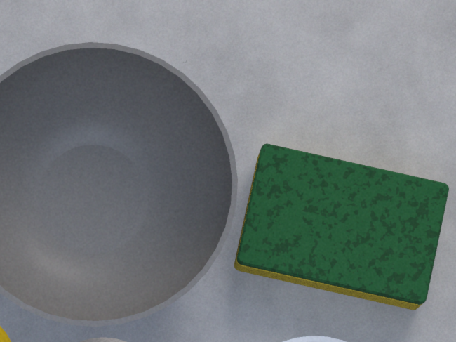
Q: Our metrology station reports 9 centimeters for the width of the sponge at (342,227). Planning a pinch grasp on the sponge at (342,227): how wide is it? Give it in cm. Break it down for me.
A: Actual size = 9.0 cm (from the question)
So the width is 9.0 cm.
